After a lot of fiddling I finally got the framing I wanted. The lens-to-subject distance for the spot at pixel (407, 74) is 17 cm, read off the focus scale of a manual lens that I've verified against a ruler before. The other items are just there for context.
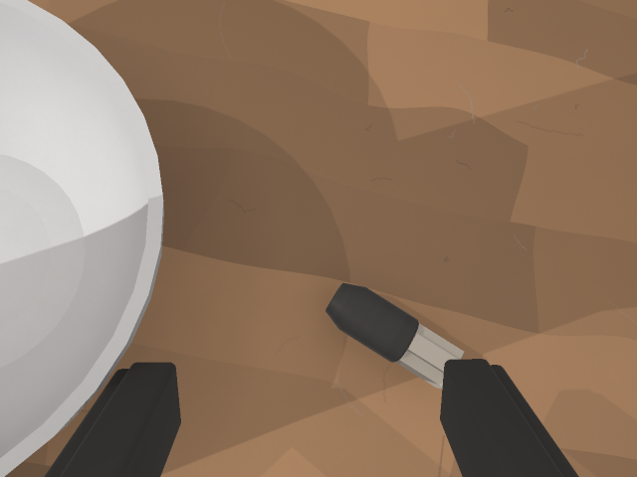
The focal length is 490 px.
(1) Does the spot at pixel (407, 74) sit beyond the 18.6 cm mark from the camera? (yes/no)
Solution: No
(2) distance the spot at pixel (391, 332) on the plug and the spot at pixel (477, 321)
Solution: About 3.4 cm
